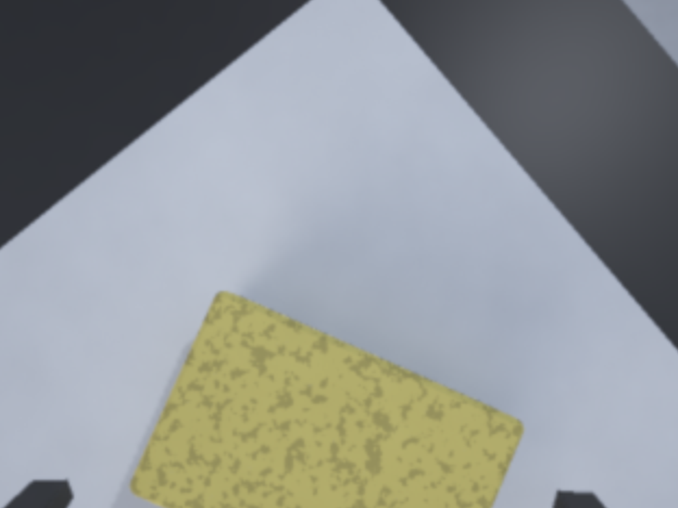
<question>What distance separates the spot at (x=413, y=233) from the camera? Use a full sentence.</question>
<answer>Seen from the camera, the spot at (x=413, y=233) lies at a depth of 197 mm.</answer>
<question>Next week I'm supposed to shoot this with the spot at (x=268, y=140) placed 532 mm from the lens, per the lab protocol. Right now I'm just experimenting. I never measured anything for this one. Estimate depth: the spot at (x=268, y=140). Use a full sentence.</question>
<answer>Along the camera's viewing axis, the spot at (x=268, y=140) is 202 mm out.</answer>
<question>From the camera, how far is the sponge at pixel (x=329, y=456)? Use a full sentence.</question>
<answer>The distance between the lens and the sponge at pixel (x=329, y=456) is 153 mm.</answer>
